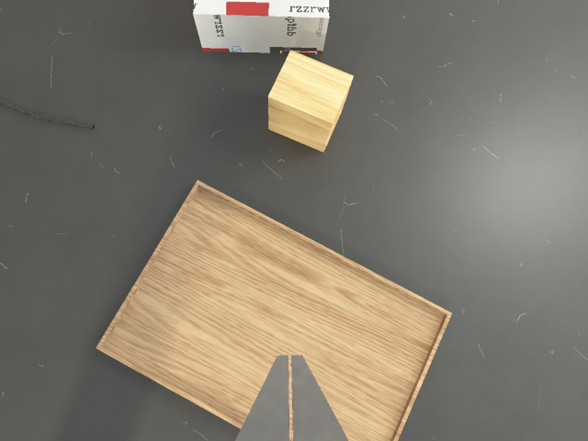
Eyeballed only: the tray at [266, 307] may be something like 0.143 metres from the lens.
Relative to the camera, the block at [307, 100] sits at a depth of 0.385 metres.
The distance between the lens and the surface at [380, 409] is 0.396 metres.
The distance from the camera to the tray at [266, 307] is 0.411 metres.
